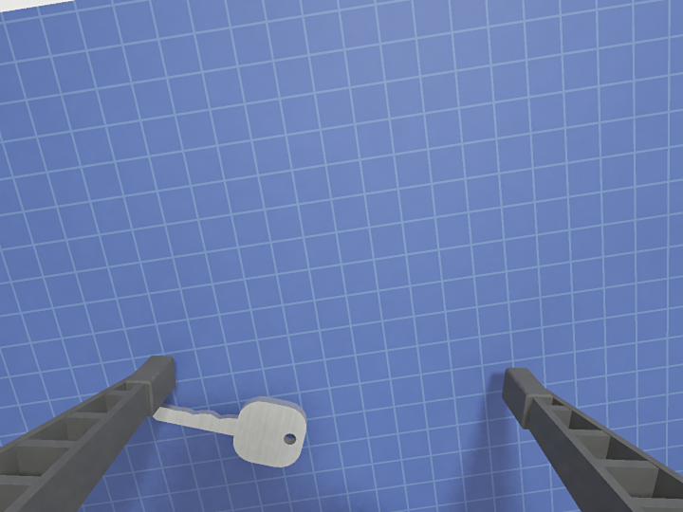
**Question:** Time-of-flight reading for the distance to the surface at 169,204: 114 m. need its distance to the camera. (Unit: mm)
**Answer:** I think there's been a mix-up: it looks like 114 mm, not 114 m.

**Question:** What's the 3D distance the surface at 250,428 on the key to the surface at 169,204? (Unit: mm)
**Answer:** roughly 73 mm

